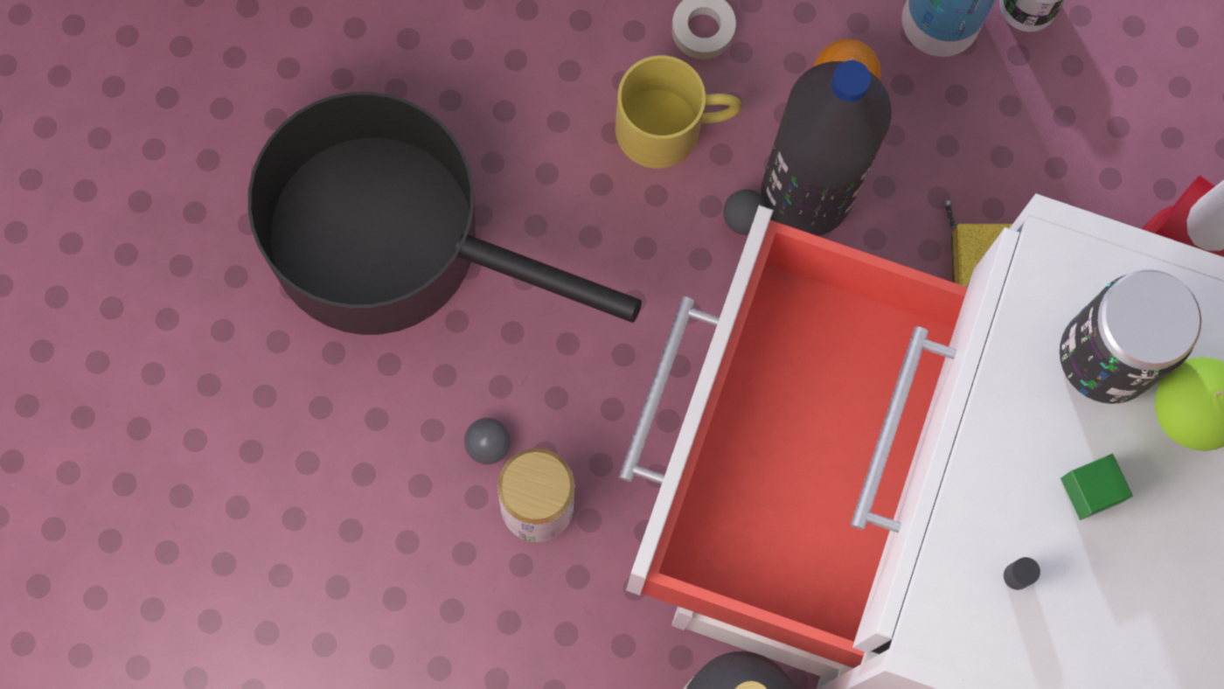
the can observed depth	179 centimetres.
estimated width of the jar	7 centimetres.
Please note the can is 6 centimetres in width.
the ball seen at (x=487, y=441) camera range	176 centimetres.
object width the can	6 centimetres.
